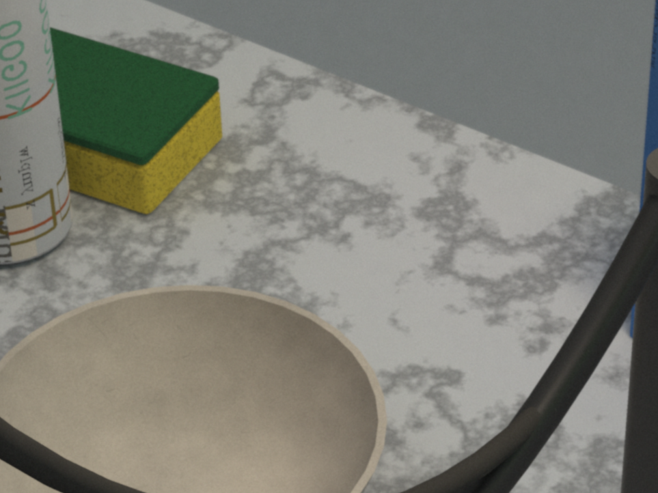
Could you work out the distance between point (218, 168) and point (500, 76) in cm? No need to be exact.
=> 116
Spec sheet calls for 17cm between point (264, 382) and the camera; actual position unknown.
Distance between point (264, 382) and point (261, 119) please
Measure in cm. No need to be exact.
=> 19
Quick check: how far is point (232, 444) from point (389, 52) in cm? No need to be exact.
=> 133
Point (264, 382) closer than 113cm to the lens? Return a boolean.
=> true
